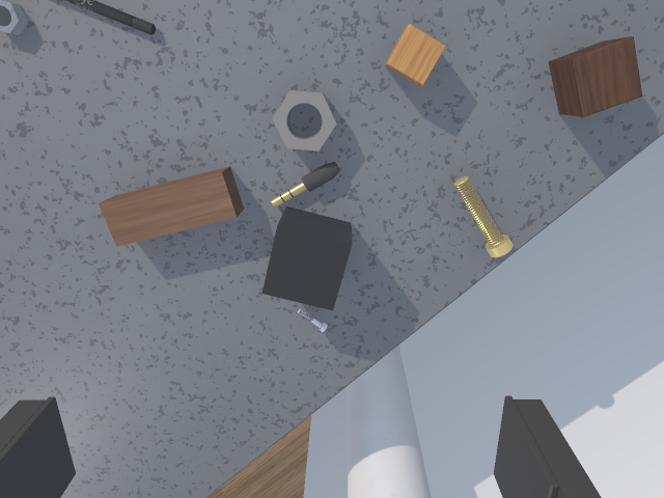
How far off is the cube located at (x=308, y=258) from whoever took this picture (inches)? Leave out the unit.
12.7
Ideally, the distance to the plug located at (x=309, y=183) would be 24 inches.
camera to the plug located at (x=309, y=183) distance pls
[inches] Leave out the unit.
13.6
